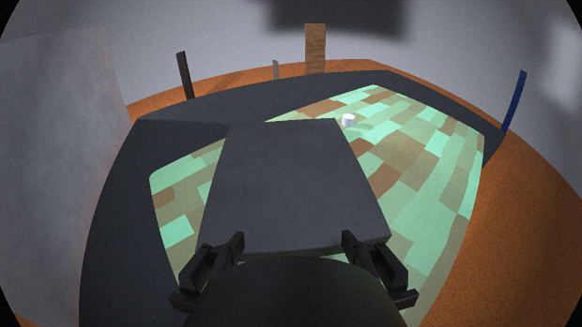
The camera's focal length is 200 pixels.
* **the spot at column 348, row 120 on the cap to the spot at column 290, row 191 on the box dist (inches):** 7.8
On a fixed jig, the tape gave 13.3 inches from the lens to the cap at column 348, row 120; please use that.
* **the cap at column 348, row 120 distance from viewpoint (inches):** 13.3
